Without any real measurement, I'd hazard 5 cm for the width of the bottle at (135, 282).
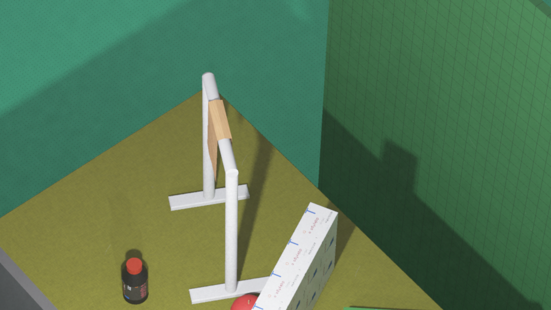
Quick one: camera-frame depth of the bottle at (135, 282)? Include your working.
Actual size ≈ 4.9 cm
Opposite edges: (122, 281), (147, 280)
Size in the image = √((147 − 122)² + (281 − 280)²) = 25 px
Focal length ≈ 2320 px
Depth = focal length × actual size / size in the image = 2320 × 4.9 / 25 = 454.7 cm
